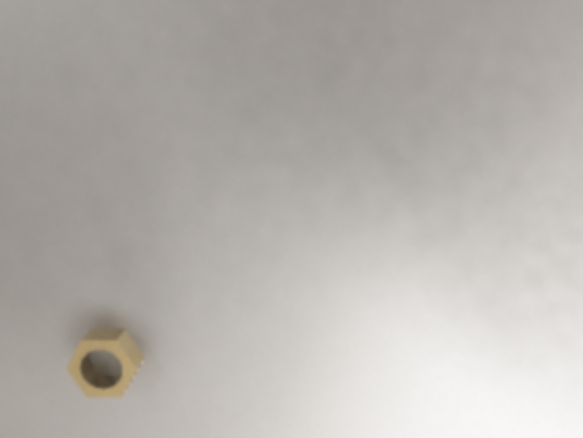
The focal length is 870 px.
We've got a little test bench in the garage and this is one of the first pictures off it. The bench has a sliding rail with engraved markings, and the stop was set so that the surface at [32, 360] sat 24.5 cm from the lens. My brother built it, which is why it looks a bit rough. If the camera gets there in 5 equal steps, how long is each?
4.9 cm
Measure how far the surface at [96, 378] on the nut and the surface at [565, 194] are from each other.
13.4 cm
